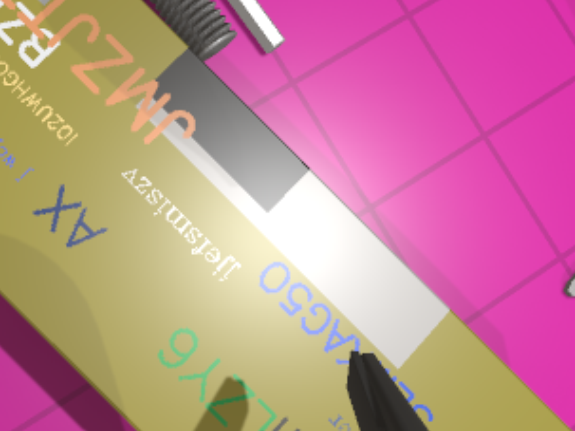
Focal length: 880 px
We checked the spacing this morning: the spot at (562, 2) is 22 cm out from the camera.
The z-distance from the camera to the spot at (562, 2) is 22 cm.
